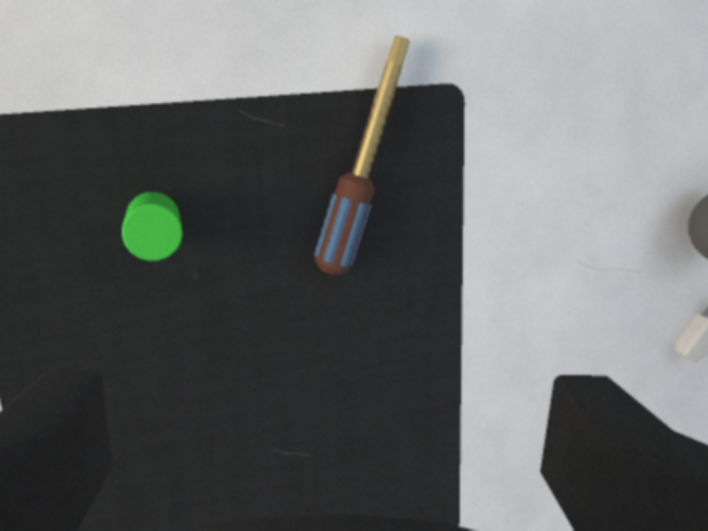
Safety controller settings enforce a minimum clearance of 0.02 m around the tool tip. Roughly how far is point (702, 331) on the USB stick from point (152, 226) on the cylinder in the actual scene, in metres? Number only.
0.288
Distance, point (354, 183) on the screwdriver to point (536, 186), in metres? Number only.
0.096
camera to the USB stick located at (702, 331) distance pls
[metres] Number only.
0.319
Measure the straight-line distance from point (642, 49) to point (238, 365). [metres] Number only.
0.232
